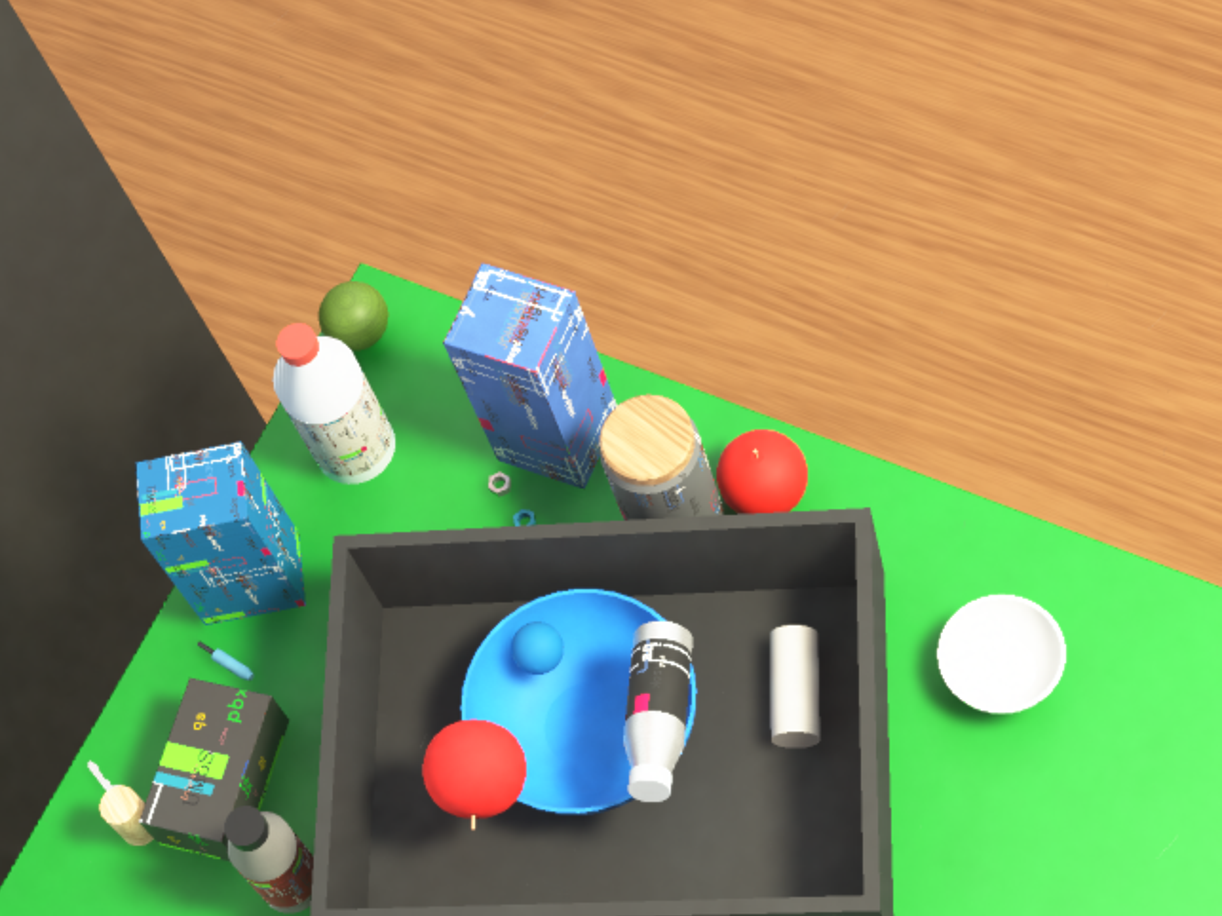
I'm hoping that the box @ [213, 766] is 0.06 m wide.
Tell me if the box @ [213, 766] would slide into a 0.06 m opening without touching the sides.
Nope.
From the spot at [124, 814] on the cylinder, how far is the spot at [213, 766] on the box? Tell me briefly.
Somewhere around 0.08 m.
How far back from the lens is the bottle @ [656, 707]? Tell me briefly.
2.14 m from the camera.
